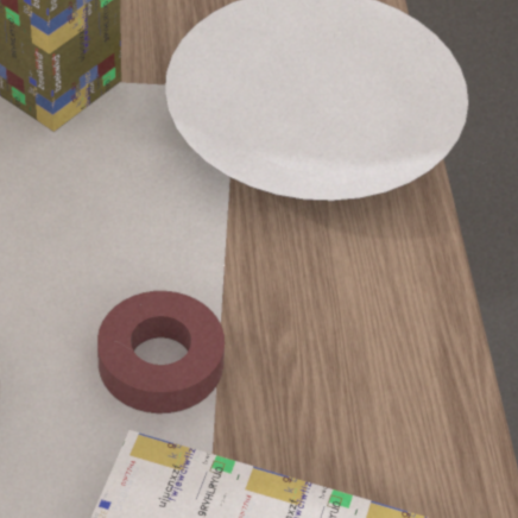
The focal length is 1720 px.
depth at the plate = 1.06 metres
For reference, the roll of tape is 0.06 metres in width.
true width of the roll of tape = 0.06 metres
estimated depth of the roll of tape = 0.81 metres
